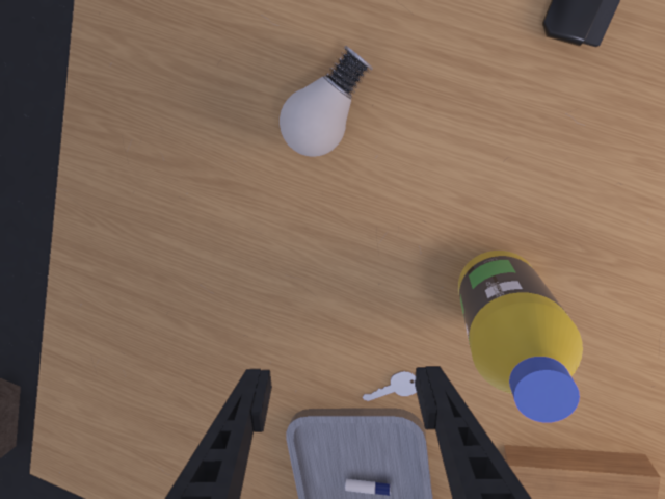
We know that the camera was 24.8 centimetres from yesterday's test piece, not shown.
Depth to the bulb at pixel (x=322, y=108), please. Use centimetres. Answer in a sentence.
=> Measured from the camera, the bulb at pixel (x=322, y=108) is 30 centimetres away.
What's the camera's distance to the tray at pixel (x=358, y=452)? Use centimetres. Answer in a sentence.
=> In camera coordinates, the tray at pixel (x=358, y=452) has a depth of 42.6 centimetres.
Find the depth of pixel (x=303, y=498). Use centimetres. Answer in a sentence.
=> In camera coordinates, pixel (x=303, y=498) has a depth of 44.5 centimetres.
